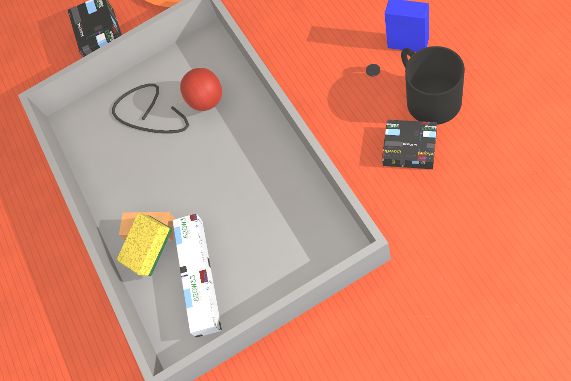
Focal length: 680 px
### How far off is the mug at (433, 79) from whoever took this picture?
116 cm

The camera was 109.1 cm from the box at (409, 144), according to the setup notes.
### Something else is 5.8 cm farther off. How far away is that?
114.9 cm

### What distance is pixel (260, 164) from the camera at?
115.7 cm

